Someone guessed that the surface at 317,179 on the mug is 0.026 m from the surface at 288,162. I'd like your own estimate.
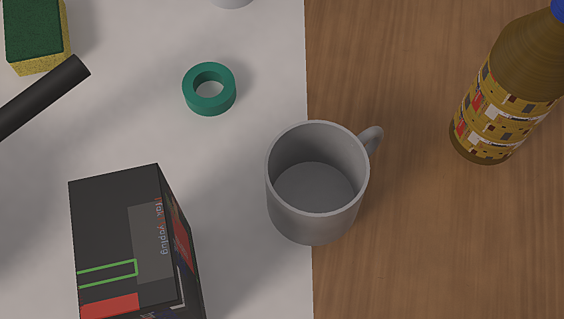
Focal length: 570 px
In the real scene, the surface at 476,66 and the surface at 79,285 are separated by 0.455 m, point to point.
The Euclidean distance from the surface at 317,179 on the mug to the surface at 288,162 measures 0.033 m.
